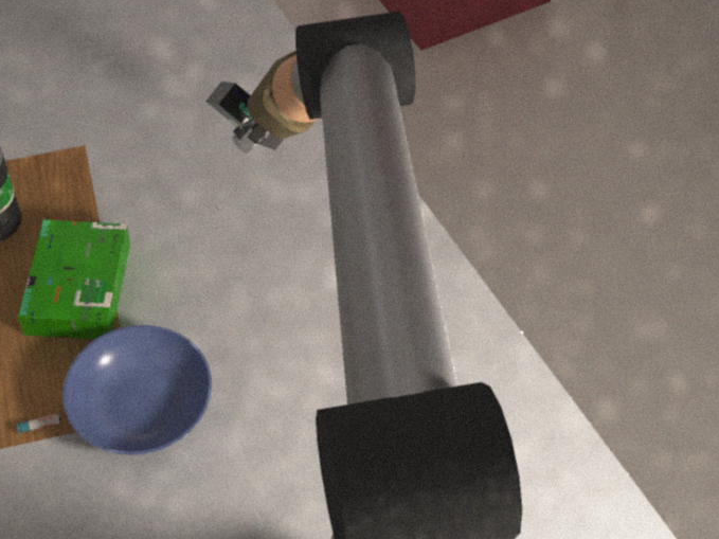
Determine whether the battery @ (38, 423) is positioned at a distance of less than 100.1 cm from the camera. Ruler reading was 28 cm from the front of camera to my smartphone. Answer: no
